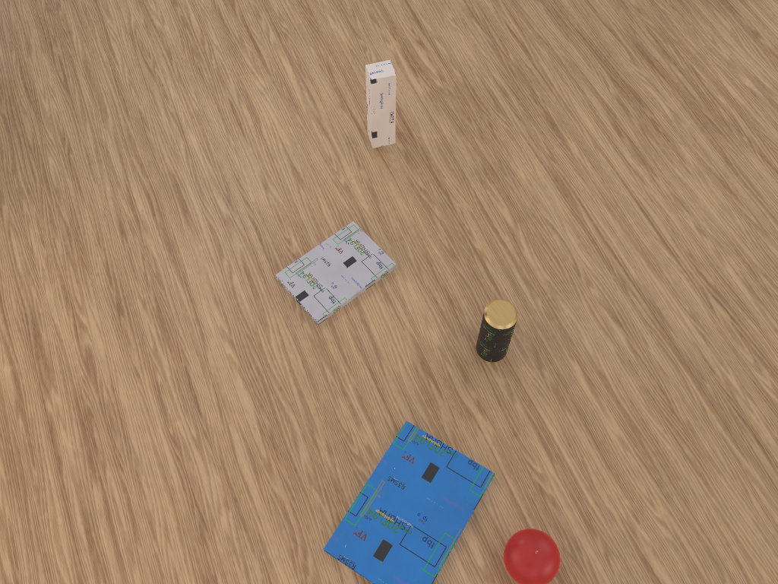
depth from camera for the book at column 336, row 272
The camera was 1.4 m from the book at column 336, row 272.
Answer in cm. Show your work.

Distance = 140.0 cm (your figure)
There's nothing to calculate: the depth is 140.0 cm.
